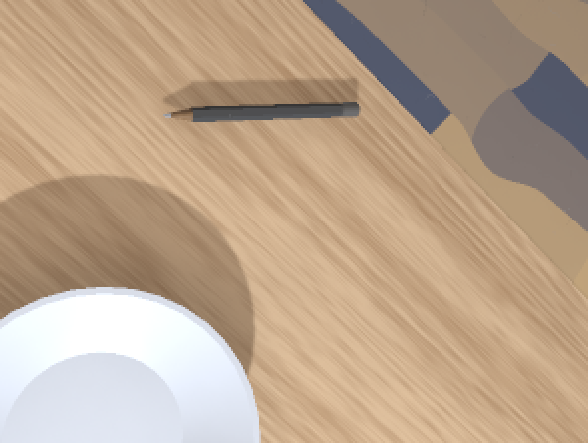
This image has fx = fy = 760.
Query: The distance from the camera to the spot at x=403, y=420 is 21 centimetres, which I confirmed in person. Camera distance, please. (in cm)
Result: 21
